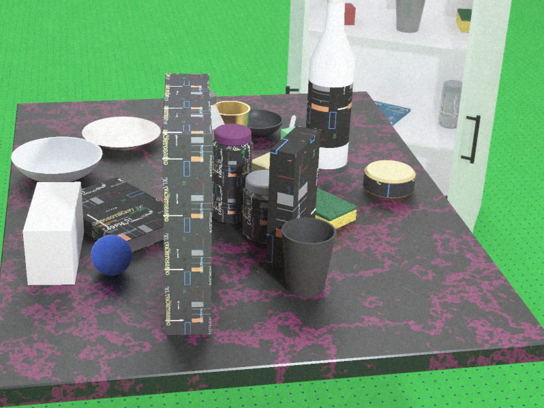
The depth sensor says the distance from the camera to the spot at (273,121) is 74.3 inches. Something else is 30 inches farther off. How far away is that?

104.3 inches.

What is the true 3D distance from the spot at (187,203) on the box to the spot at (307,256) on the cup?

8.4 inches.

